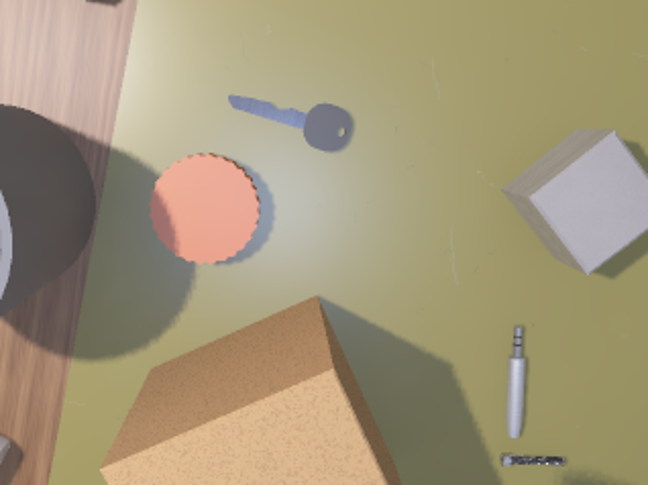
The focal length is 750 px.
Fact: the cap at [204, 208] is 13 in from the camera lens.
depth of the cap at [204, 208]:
13 in
